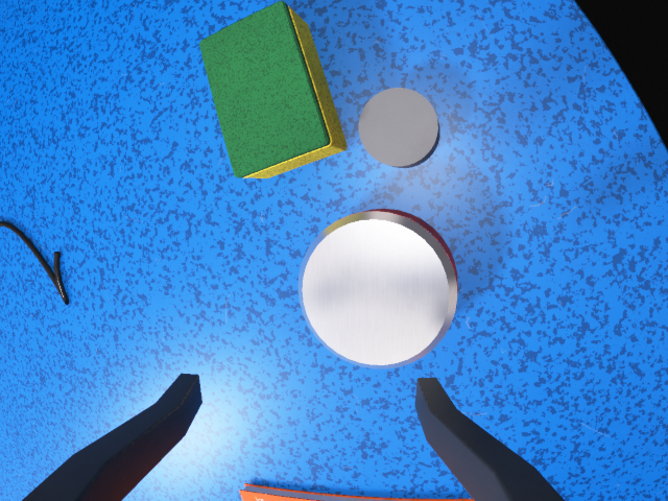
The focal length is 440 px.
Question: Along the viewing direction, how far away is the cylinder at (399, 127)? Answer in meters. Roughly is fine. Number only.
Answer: 0.22

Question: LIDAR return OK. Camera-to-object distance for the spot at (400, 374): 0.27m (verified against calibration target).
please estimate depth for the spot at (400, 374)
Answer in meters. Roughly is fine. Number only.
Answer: 0.27

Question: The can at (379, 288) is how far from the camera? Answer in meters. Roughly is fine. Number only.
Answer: 0.23

